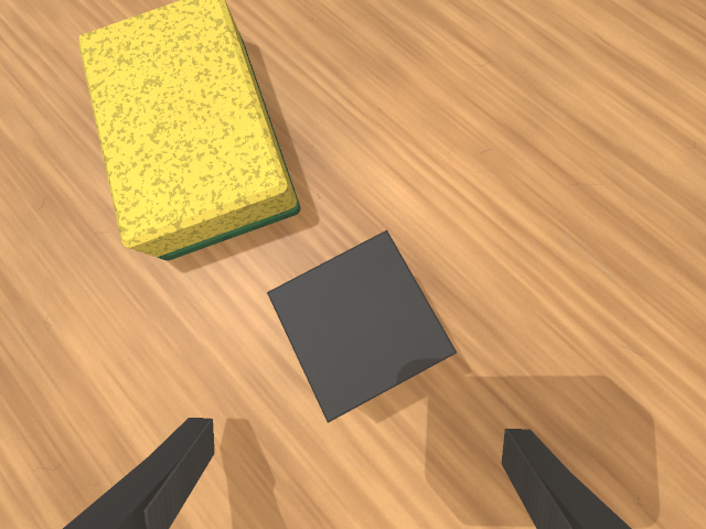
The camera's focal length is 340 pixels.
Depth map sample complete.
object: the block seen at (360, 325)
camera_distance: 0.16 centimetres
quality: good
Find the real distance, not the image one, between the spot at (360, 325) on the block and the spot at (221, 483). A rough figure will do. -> 8 centimetres
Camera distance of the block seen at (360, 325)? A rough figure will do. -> I think there's been a mix-up: it looks like 9 centimetres, not 0.16 centimetres.
